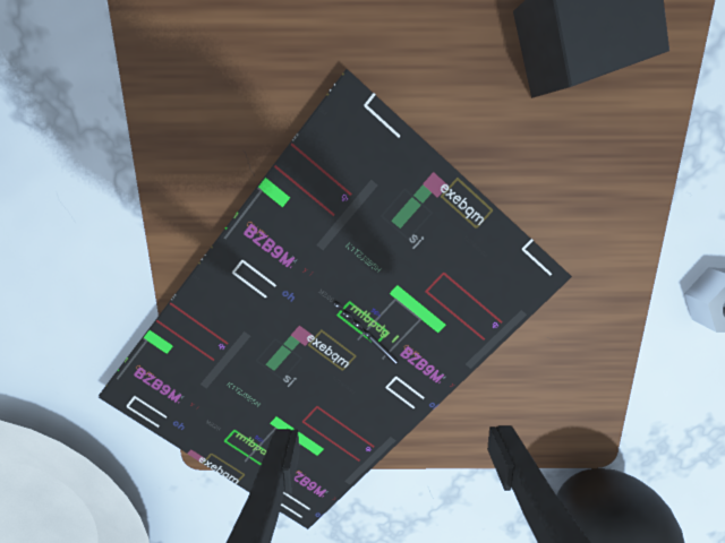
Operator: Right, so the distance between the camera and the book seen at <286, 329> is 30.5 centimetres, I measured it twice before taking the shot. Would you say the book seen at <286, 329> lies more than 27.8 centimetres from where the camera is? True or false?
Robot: true
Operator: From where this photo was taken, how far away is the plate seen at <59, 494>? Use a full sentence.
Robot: The distance between the lens and the plate seen at <59, 494> is 36.1 centimetres.
